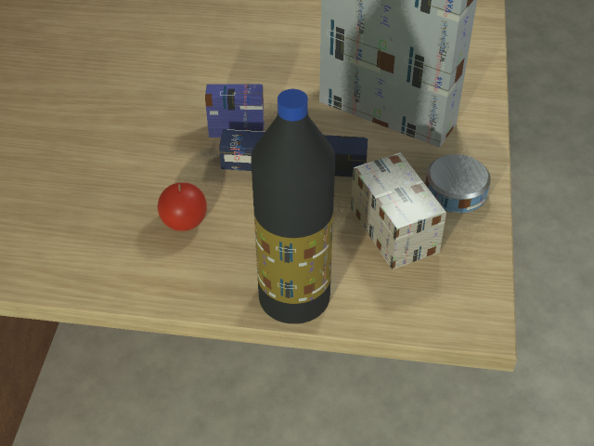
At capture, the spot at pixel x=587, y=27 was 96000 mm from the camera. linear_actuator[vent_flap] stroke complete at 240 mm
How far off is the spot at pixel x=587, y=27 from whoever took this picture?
Roughly 2818 mm. The 96000 mm figure must have the wrong number or unit.
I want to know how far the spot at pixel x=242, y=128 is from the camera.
1300 mm
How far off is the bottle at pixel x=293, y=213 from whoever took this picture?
948 mm
